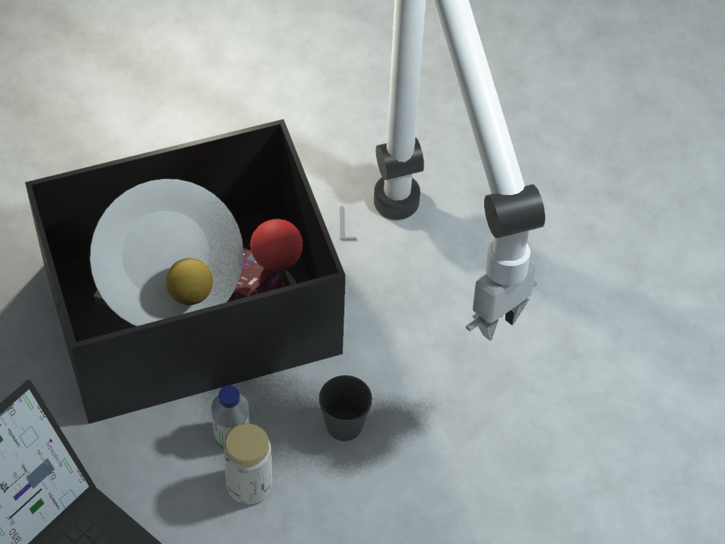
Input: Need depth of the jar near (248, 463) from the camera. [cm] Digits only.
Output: 236
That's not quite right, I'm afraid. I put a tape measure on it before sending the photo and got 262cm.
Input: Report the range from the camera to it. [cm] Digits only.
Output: 262
